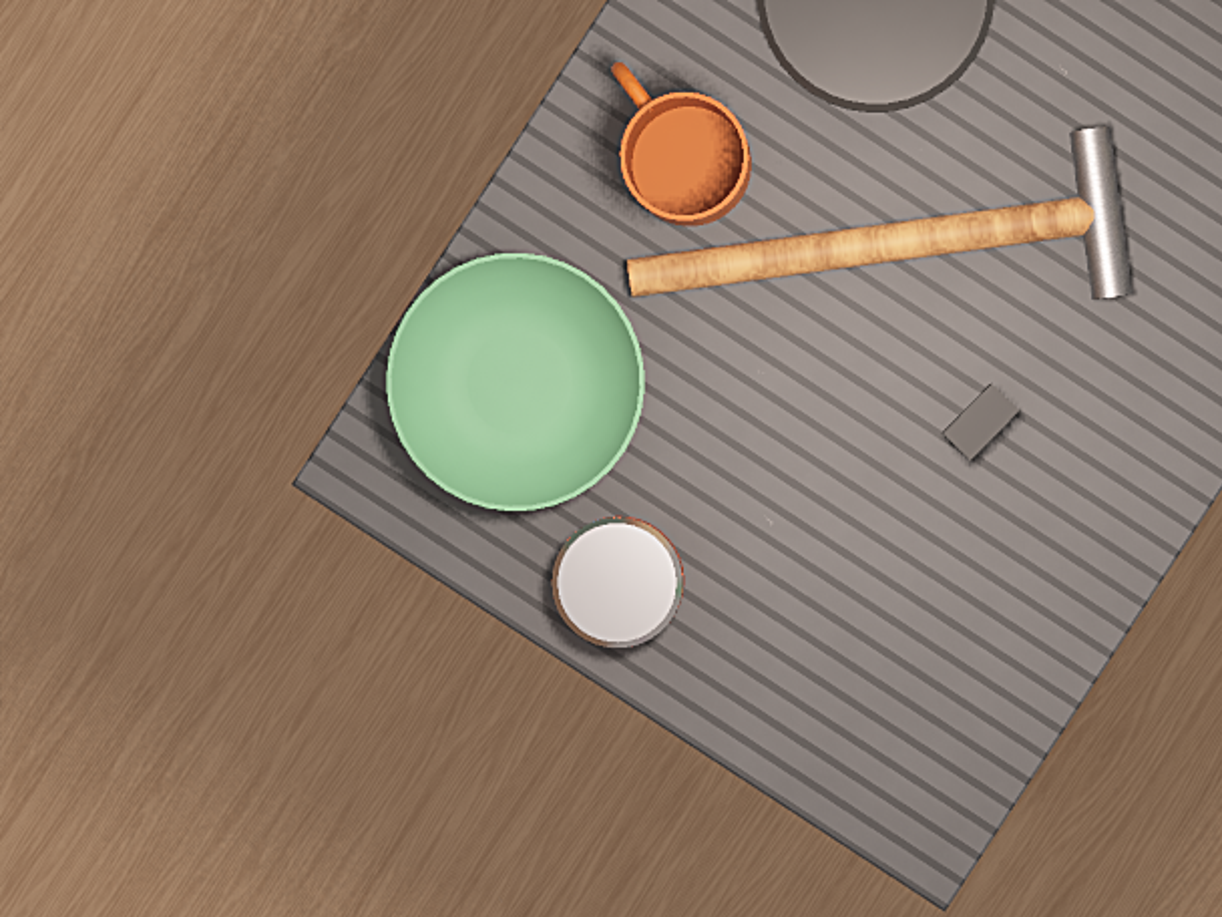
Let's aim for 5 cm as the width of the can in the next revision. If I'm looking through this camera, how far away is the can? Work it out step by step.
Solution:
Actual size ≈ 8.4 cm
Edge pixels: (553, 582), (682, 582)
Size in pixels = 682 - 553 = 129 px
Focal length ≈ 4390 px
Distance from the camera = focal length × actual size / size in pixels = 4390 × 8.4 / 129 = 285.9 cm
